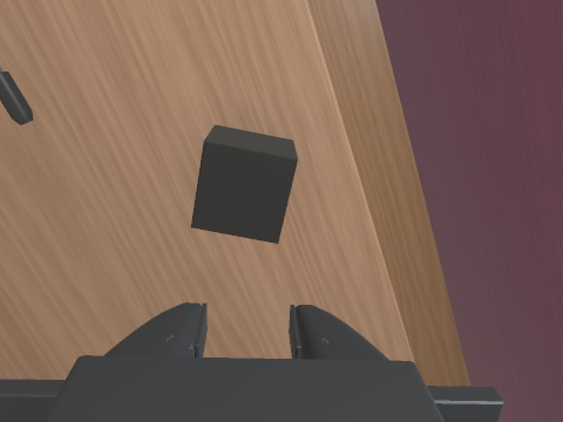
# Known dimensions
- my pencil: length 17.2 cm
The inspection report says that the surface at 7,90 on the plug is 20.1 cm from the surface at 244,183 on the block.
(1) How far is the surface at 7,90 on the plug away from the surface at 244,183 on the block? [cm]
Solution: 20.1 cm
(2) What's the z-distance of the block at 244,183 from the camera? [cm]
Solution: 30.3 cm
